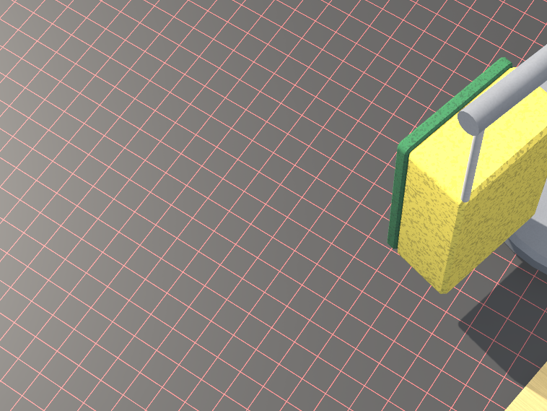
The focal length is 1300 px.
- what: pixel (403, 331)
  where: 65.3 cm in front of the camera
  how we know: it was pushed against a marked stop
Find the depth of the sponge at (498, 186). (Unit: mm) 543 mm
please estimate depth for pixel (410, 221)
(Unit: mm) 582 mm
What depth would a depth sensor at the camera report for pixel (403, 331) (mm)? 653 mm
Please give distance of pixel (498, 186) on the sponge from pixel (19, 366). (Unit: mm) 262 mm
